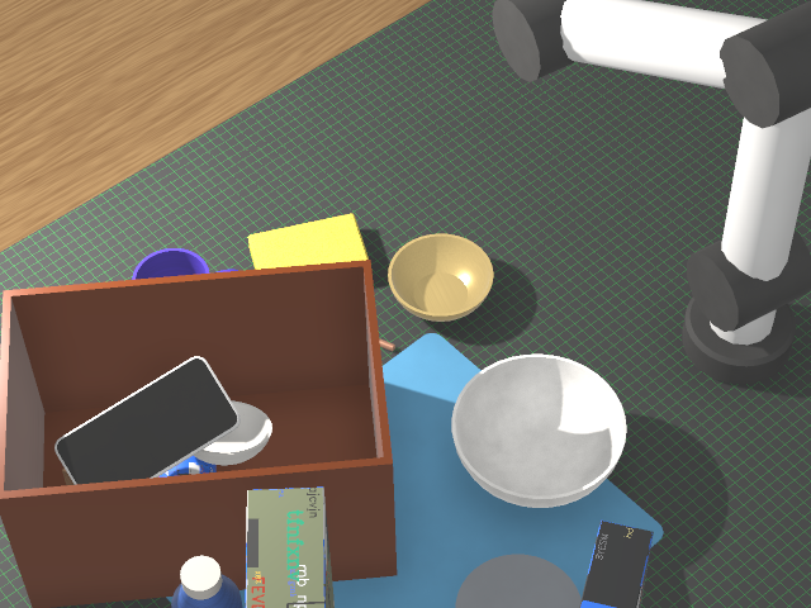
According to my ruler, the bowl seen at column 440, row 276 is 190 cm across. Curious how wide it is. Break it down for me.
190 cm can't be right, so I'll go by the picture.
Depth: about 175.0 cm
Endpoints: (388, 277), (492, 277)
Size in the image = 492 - 388 = 104 px
Focal length: about 1920 px
Actual size = depth * size in the image / focal length = 175.0 * 104 / 1920 = 9.5 cm
